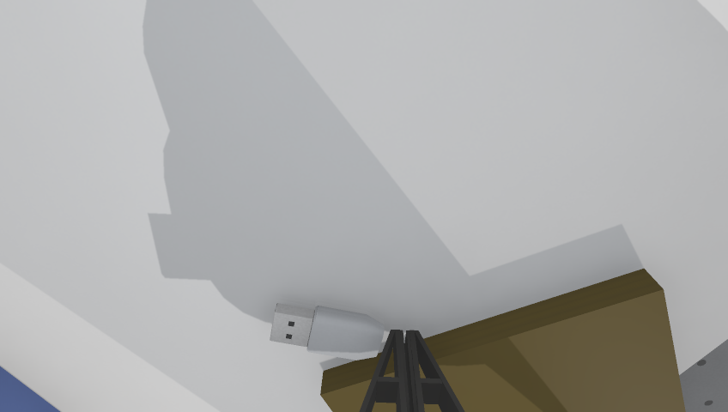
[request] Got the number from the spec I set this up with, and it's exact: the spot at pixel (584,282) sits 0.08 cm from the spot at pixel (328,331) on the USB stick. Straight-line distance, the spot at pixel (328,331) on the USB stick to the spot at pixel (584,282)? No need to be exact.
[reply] I think there's been a mix-up: it looks like 0.08 m, not 0.08 cm.
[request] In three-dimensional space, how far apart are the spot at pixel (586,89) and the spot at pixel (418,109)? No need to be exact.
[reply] about 0.04 m
